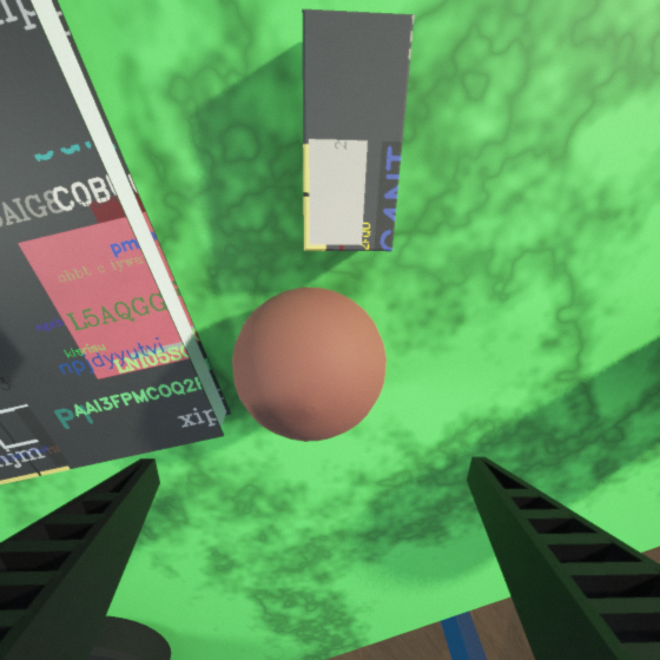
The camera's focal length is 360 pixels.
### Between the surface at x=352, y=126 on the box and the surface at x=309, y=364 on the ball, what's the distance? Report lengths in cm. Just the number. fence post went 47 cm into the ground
7.2

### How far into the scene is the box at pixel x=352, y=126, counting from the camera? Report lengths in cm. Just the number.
10.5

